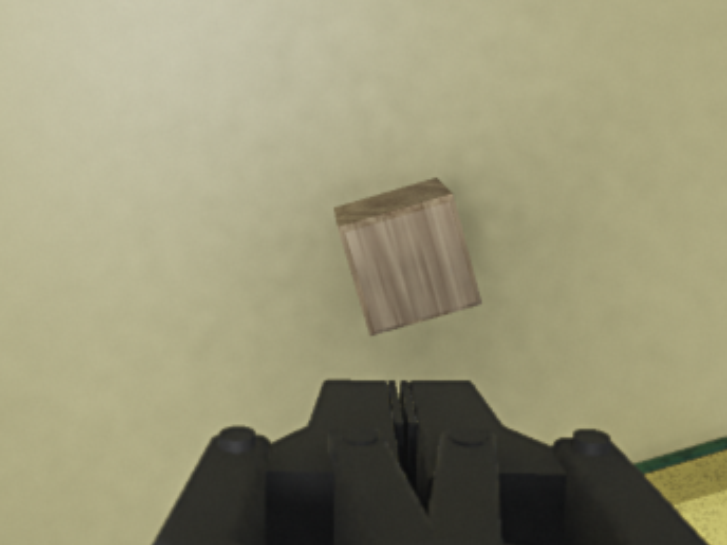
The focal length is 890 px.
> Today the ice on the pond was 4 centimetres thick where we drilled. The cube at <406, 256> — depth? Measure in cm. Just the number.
21.3
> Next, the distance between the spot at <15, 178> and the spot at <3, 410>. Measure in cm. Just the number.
6.6
